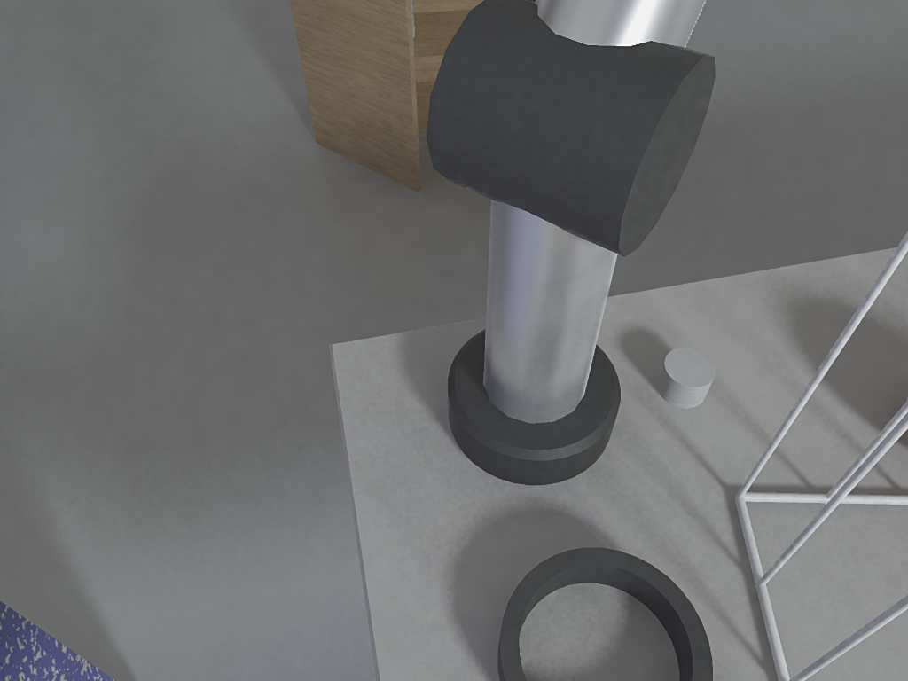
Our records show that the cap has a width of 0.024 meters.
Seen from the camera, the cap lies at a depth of 0.35 meters.
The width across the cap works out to 0.024 meters.
